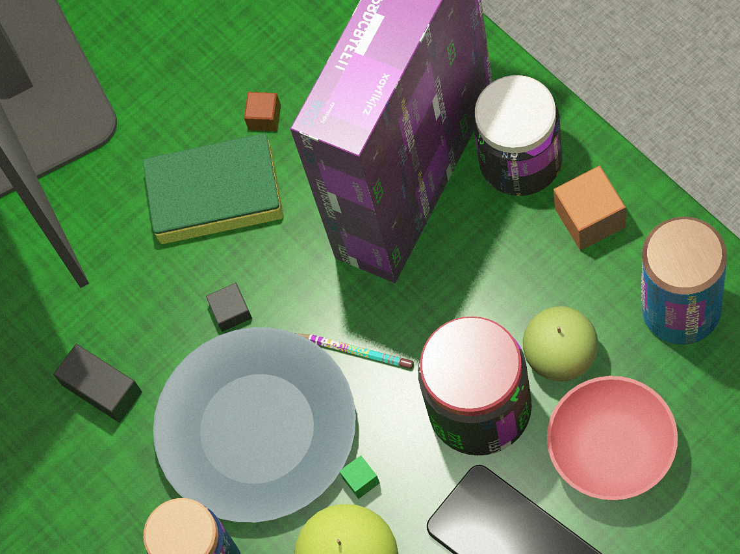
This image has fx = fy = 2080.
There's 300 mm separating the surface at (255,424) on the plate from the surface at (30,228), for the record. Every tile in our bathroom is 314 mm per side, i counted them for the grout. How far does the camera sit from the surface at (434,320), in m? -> roughly 1.88 m
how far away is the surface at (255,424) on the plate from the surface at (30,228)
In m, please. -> 0.3 m
